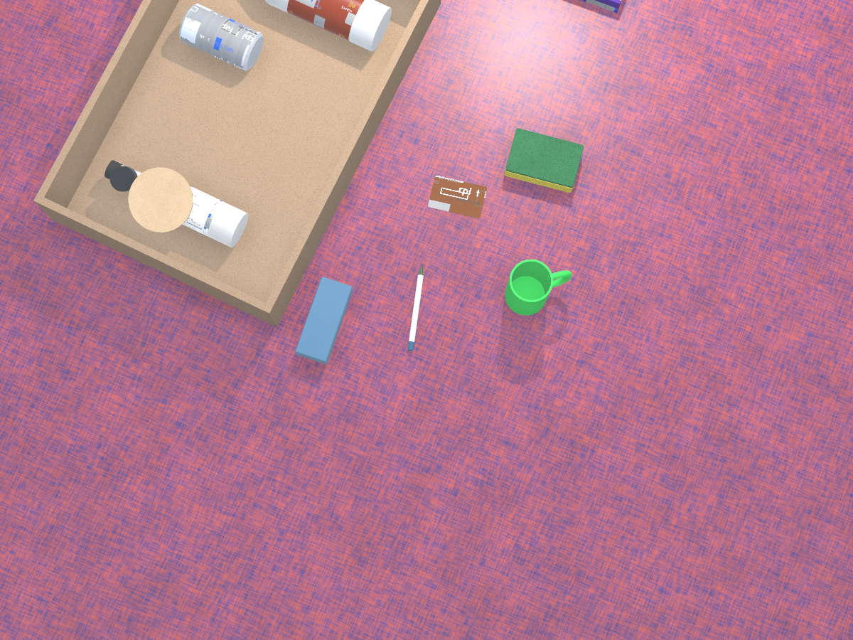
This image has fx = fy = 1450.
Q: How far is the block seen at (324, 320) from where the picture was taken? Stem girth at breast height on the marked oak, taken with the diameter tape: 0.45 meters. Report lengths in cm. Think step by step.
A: Real size ≈ 5.3 cm
Edges: (307, 314), (340, 326)
Size in the image = √((340 − 307)² + (326 − 314)²) = 35 px
Distance = focal length × real size / size in the image = 1450 × 5.3 / 35 = 219.6 cm
